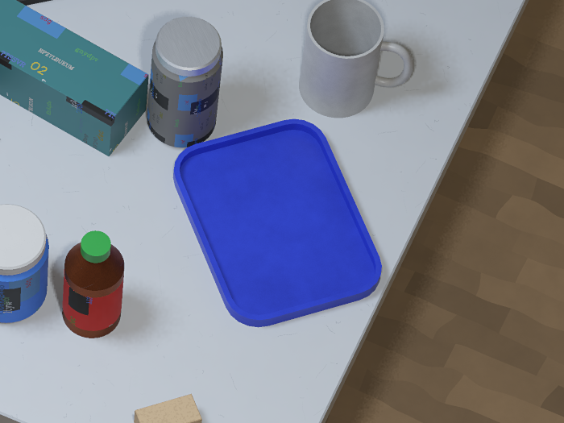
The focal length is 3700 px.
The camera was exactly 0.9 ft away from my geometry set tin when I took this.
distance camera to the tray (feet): 12.7
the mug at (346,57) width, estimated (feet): 0.4
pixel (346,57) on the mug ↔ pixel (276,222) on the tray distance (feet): 0.6
